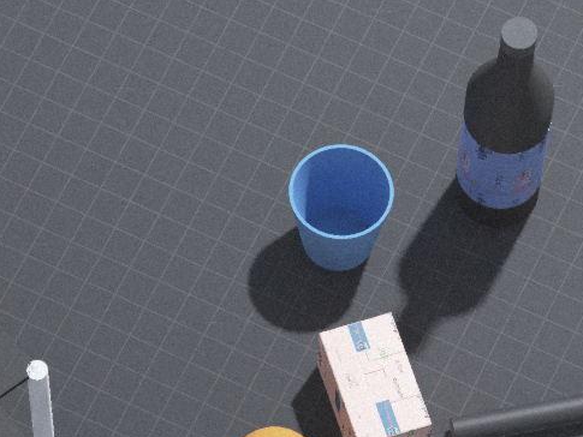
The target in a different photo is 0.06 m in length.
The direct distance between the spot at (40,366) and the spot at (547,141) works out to 0.61 m.
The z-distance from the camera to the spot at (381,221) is 3.52 m.
